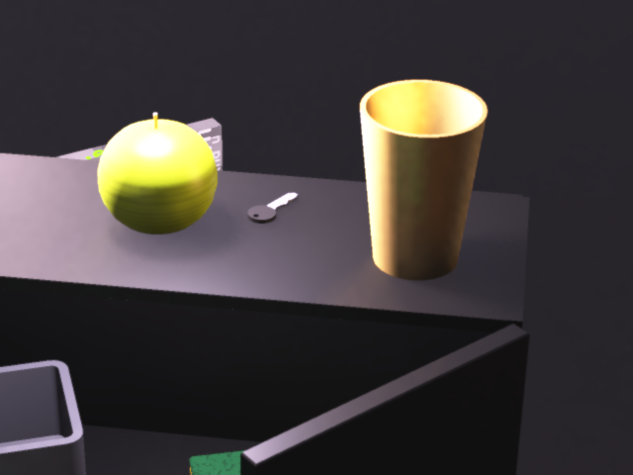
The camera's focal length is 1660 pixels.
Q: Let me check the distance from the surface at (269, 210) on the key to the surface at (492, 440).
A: I'd say 0.218 m.
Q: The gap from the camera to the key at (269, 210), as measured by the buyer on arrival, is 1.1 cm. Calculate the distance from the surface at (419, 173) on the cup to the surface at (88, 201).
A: Just about 0.25 m.
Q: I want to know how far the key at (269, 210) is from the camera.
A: That 1.1 cm doesn't fit this picture. I'd estimate 1.103 m.
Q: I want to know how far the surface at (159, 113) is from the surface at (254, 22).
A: My estimate is 0.679 m.
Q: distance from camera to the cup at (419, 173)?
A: Its depth is about 0.988 m.
